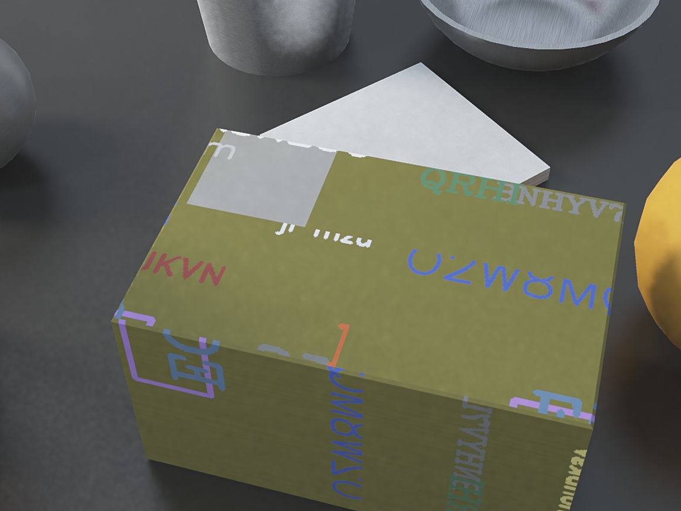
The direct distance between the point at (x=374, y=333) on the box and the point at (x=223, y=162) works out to 76 mm.
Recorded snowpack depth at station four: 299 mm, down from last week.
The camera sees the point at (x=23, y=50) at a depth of 459 mm.
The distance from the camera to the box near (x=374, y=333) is 269 mm.
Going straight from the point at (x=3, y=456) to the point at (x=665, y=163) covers 258 mm.
